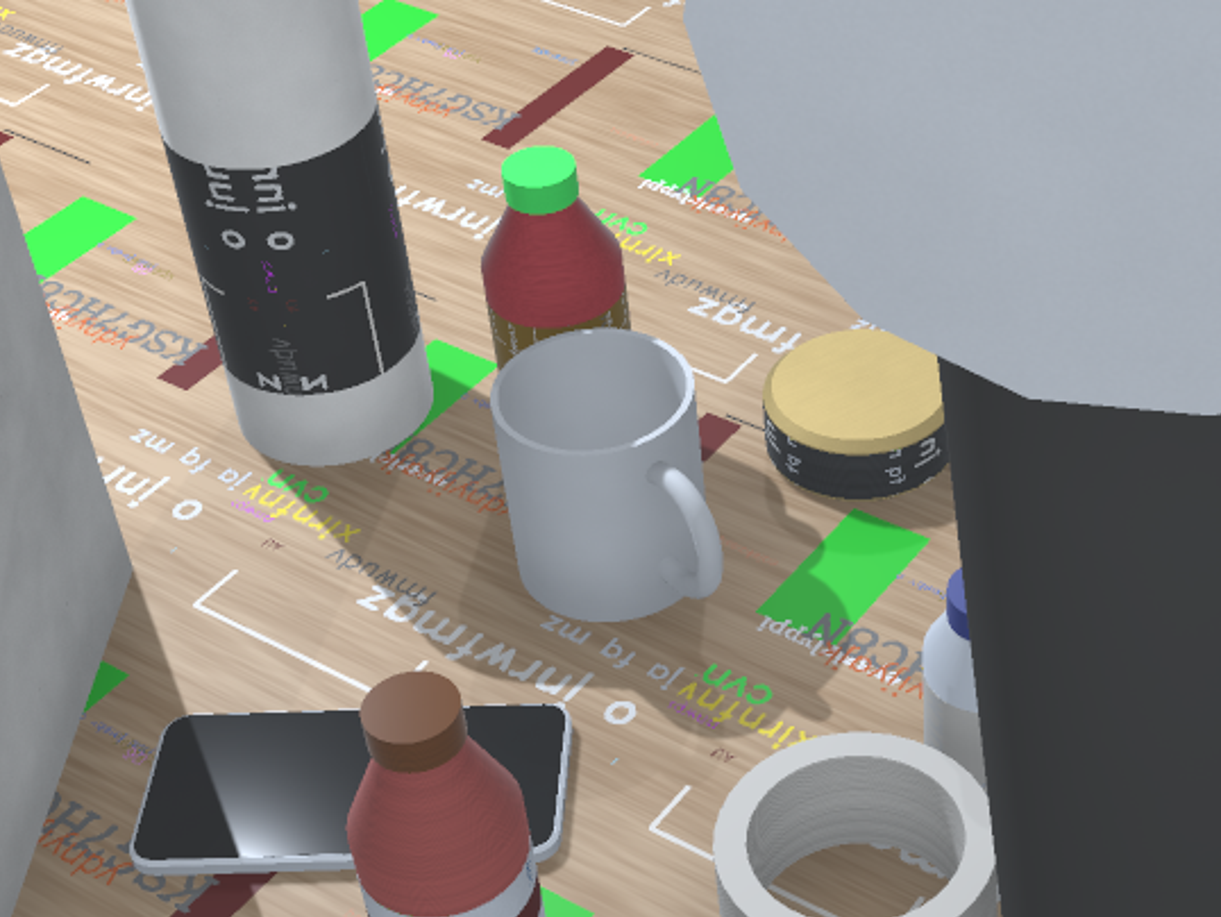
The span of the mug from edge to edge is 7.7 centimetres.
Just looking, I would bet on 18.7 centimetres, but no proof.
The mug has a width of 7.7 centimetres.
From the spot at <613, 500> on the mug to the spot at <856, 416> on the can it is 13.1 centimetres.
